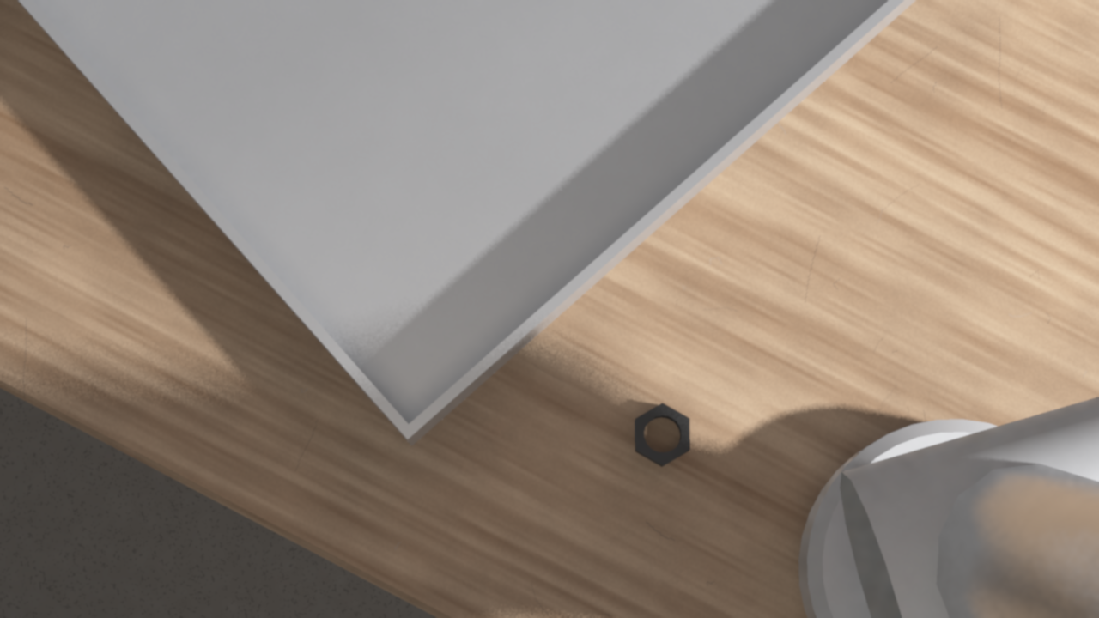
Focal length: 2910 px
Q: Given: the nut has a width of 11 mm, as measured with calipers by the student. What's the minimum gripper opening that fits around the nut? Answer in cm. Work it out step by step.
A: Physical size = 1.1 cm (as stated)
Answer: 1.1 cm
